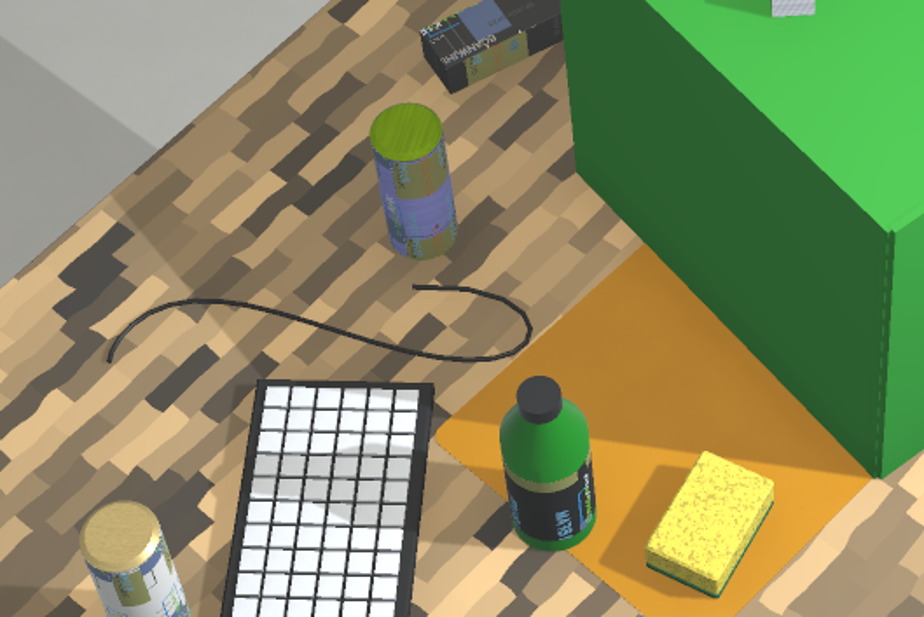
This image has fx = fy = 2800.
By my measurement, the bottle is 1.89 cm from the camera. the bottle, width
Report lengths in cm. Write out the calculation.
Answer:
1.89 cm can't be right, so I'll go by the picture.
Depth ≈ 188.6 cm
Edges: (504, 470), (590, 457)
Span in pixels = √((590 − 504)² + (470 − 457)²) = 87 px
True span = depth × span in pixels ÷ focal length = 188.6 × 87 ÷ 2800 = 5.9 cm
